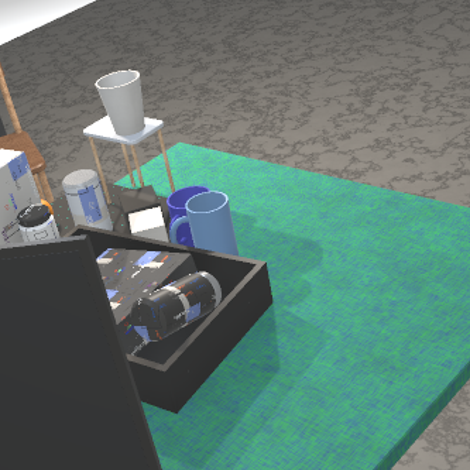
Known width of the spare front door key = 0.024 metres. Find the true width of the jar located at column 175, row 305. around 0.059 metres
